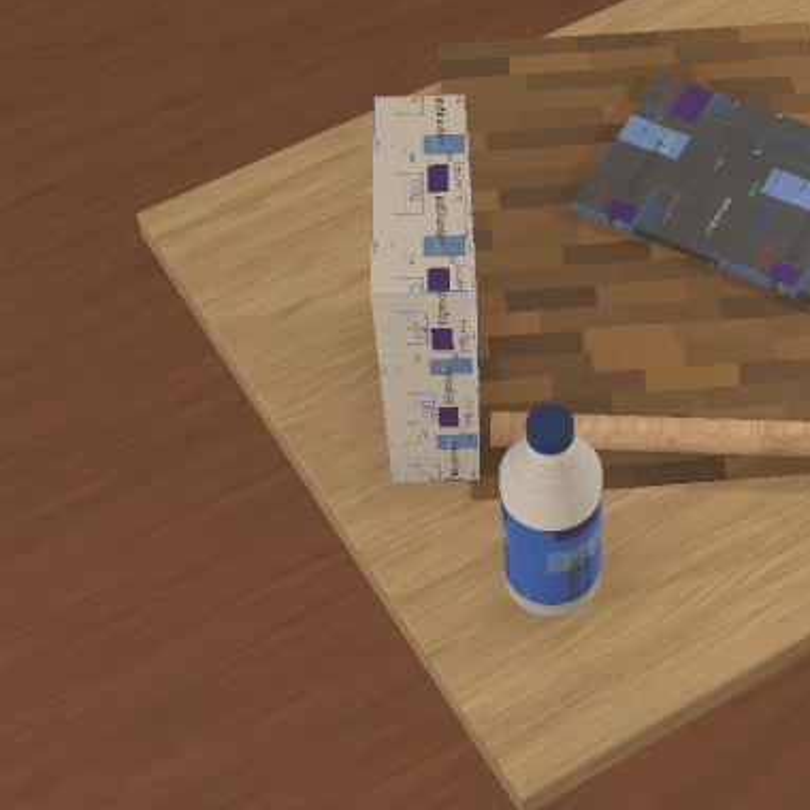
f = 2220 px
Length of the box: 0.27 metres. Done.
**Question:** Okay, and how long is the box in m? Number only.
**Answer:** 0.27

